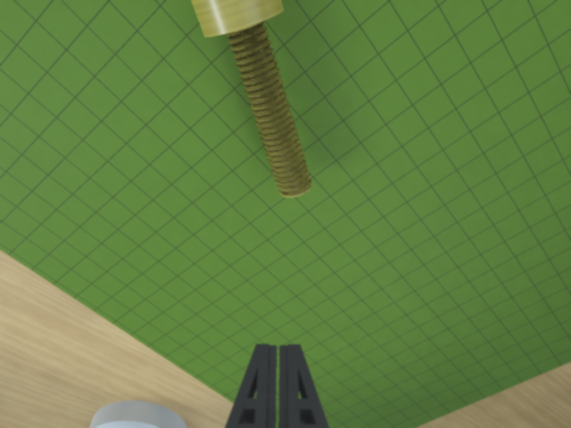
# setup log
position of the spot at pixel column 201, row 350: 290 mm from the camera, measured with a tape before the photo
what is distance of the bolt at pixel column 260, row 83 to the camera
169 mm.
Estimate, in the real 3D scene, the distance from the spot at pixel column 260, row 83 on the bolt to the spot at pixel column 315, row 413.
I get 130 mm.
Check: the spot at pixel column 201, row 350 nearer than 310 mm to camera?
Yep
